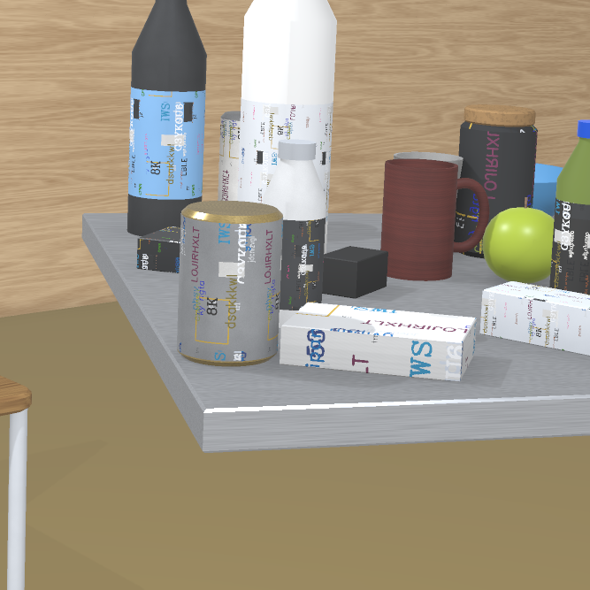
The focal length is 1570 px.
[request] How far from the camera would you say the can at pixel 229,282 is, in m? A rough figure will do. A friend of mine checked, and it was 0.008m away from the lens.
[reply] About 1.11m, going by the photo. Is 0.008m a typo?
